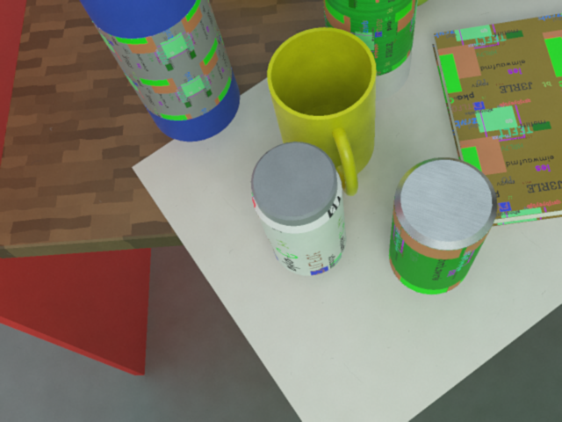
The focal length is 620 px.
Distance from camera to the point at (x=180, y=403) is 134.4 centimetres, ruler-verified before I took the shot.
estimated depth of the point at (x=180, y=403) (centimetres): 134.4
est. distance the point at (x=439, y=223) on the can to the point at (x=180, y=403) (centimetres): 104.9
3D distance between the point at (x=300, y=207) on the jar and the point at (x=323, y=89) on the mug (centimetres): 19.8
